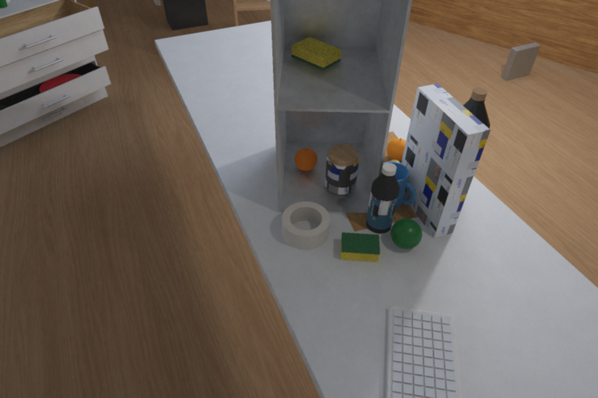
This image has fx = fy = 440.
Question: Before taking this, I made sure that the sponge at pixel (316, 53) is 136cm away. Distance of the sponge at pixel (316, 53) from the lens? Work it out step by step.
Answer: Distance = 136.0 cm (given)
So the depth is 136.0 cm.
